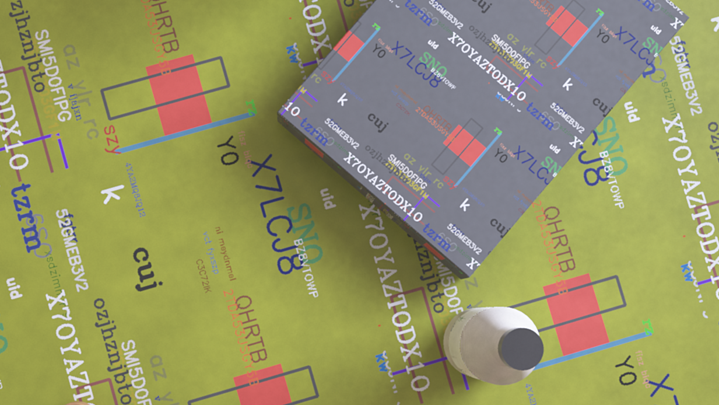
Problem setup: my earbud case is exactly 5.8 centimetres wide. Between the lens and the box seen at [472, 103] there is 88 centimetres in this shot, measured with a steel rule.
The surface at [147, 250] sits 91 centimetres from the camera.
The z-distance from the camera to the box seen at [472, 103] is 88 centimetres.
